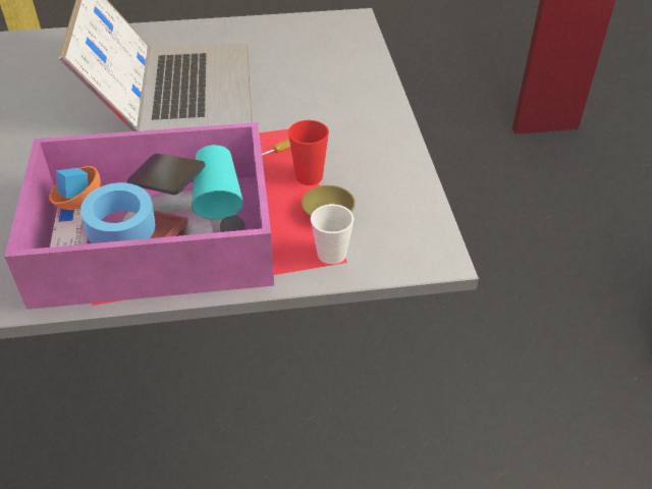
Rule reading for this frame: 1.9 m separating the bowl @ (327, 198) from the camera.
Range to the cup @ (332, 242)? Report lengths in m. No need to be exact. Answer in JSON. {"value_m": 1.68}
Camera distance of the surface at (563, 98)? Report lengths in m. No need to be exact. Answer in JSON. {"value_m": 4.15}
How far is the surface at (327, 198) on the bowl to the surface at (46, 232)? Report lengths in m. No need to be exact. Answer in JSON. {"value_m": 0.69}
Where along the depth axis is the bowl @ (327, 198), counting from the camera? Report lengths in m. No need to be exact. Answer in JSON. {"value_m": 1.9}
